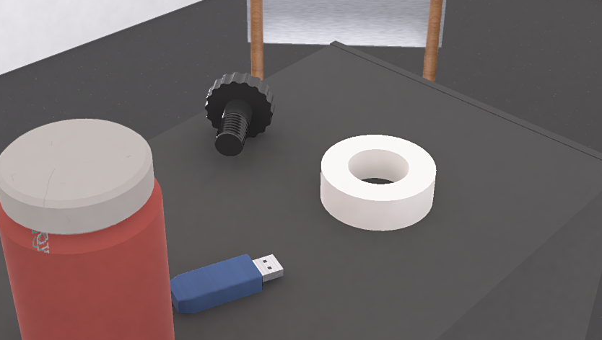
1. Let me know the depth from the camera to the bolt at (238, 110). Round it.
0.54 m
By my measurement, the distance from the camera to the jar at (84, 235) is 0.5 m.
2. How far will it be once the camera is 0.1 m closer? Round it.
0.4 m
